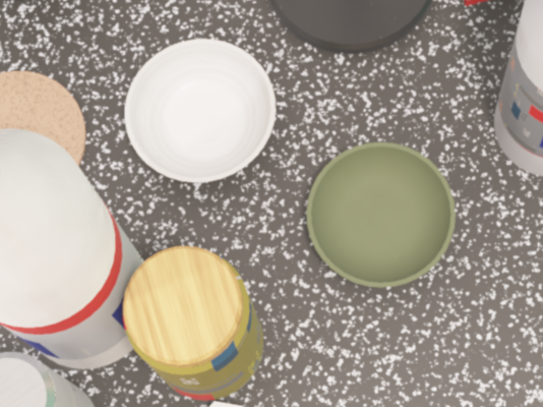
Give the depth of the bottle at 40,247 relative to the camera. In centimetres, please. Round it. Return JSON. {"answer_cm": 66}
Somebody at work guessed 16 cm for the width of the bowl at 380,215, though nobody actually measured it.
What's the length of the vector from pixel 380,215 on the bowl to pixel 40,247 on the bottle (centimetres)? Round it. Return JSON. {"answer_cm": 31}
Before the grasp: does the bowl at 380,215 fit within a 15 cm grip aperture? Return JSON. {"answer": true}
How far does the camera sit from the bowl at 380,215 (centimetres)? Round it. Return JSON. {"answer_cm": 92}
